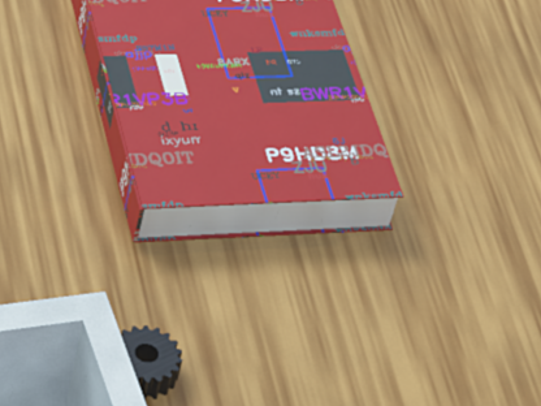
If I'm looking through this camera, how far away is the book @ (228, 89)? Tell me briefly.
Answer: Roughly 1093 mm.
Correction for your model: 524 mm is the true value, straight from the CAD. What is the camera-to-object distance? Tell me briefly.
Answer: 524 mm, as you mentioned.
